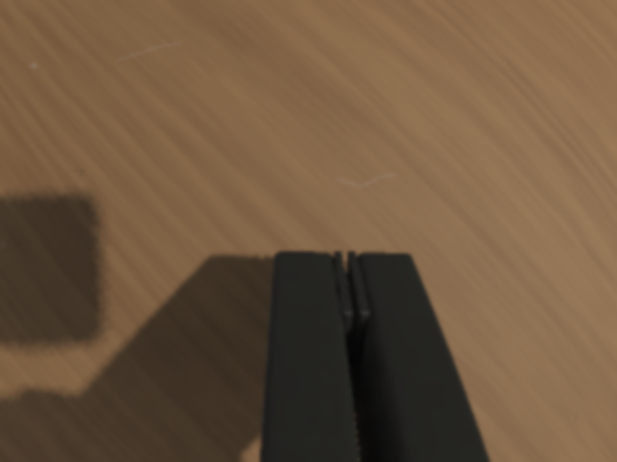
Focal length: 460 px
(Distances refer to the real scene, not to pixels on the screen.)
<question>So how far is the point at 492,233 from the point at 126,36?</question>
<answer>11.2 cm</answer>
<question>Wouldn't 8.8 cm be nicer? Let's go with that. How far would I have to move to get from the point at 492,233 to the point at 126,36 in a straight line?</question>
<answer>11.2 cm</answer>
